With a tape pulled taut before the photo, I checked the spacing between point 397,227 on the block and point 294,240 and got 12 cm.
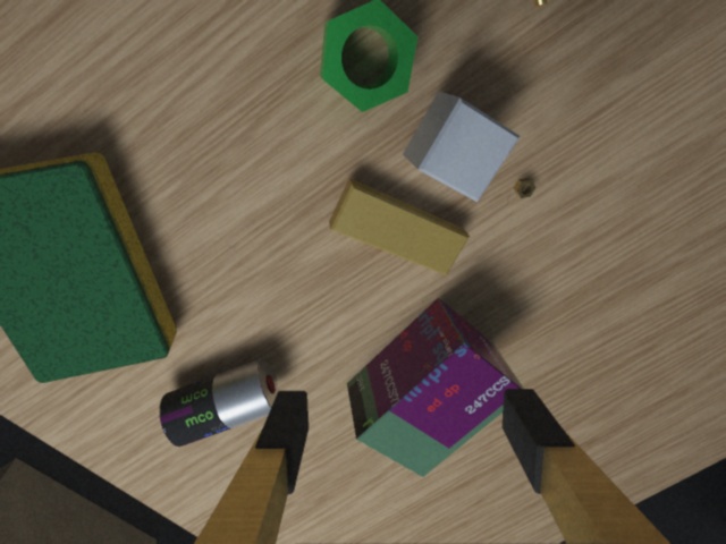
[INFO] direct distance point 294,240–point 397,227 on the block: 12 cm
